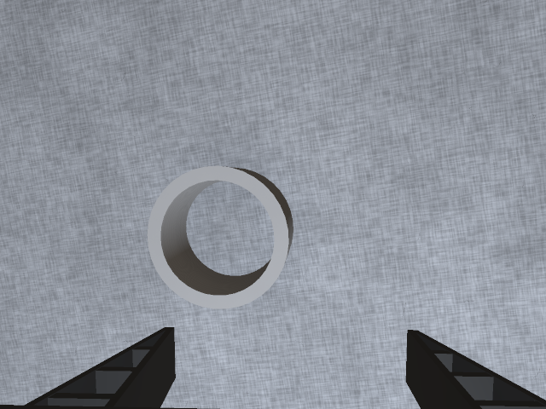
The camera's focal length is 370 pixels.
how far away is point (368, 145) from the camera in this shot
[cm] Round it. 27 centimeters.
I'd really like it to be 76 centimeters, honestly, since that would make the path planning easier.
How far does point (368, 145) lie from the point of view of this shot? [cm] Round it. 27 centimeters.
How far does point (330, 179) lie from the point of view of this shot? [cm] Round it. 27 centimeters.
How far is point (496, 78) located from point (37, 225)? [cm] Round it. 37 centimeters.
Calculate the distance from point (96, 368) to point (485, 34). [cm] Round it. 30 centimeters.
